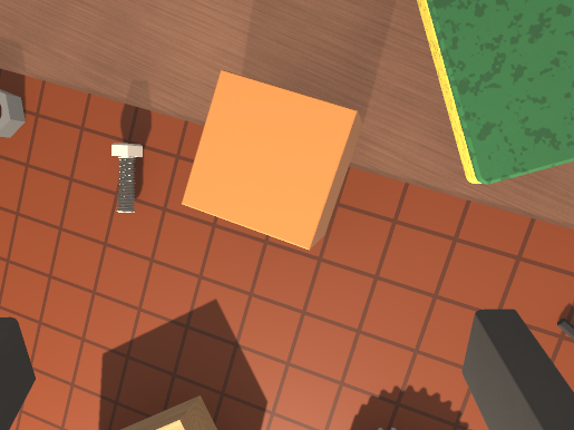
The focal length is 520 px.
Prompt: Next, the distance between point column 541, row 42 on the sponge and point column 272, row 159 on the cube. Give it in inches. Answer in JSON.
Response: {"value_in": 3.6}

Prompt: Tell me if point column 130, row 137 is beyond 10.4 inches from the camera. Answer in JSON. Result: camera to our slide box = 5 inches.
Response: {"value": false}

